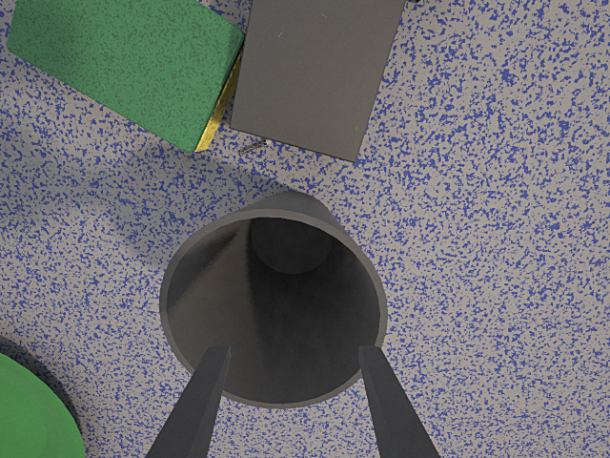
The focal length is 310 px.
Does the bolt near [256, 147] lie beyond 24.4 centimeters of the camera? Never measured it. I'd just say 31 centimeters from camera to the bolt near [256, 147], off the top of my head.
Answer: no
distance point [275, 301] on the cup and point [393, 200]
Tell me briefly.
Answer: Just about 10.2 centimeters.
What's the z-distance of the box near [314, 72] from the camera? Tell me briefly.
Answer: It's about 15.1 centimeters away.
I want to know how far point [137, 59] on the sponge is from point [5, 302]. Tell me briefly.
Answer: My estimate is 22.6 centimeters.
